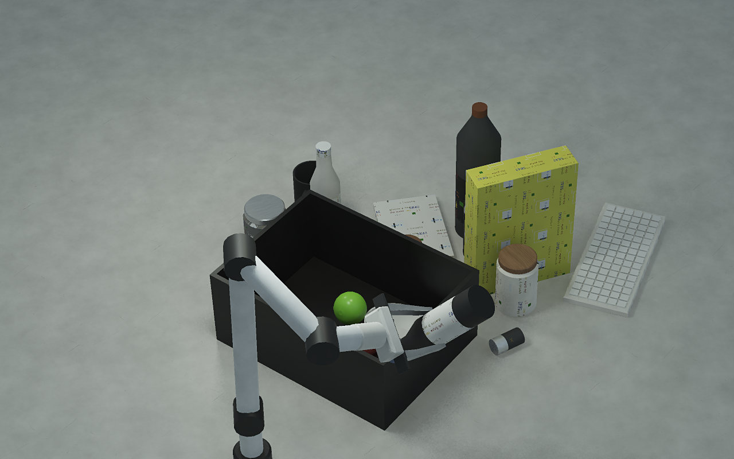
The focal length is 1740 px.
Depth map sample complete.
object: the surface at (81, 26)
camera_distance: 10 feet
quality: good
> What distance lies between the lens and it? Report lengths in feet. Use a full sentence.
The distance between the lens and the surface at (81, 26) is 10 feet.
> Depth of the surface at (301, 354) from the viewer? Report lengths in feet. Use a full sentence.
The z-distance from the camera to the surface at (301, 354) is 7.7 feet.
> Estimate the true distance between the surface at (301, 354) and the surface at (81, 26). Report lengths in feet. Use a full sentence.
The 3D distance between the surface at (301, 354) and the surface at (81, 26) comes to 3.2 feet.
